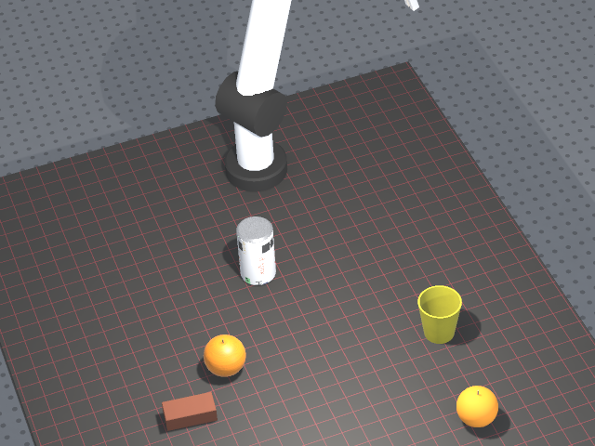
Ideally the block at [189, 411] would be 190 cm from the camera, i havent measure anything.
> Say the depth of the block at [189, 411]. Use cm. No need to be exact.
~307 cm
